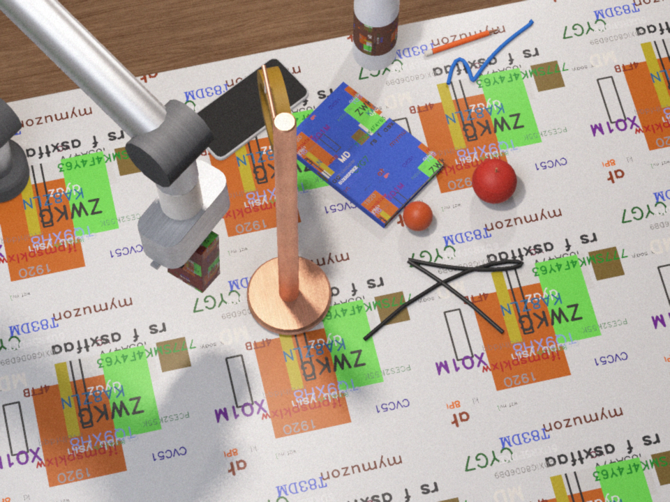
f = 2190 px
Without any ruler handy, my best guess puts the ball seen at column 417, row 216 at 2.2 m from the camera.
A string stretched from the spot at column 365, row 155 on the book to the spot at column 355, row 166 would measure 0.02 m.
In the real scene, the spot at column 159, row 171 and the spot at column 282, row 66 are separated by 0.68 m, point to point.
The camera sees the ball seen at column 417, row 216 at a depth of 2.86 m.
